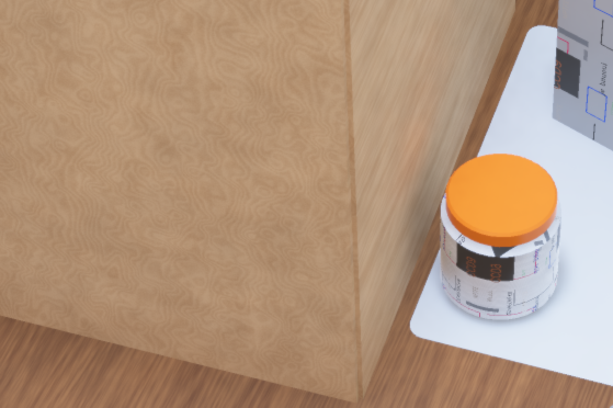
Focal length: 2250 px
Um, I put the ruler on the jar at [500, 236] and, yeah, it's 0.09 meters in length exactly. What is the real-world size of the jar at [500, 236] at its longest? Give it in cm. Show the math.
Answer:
Physical span ~ 9.0 cm (your figure)
No estimate is needed, so the answer is 9.0 cm.
